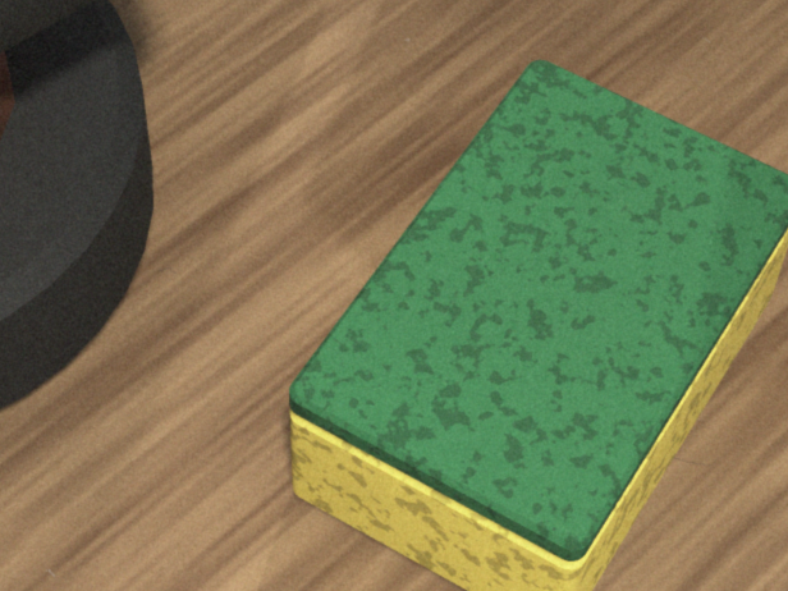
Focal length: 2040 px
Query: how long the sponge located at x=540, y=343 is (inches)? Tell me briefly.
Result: 3.7 inches, roughly.
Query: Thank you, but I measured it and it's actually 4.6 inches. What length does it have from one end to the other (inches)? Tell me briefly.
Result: 4.6 inches, as you mentioned.
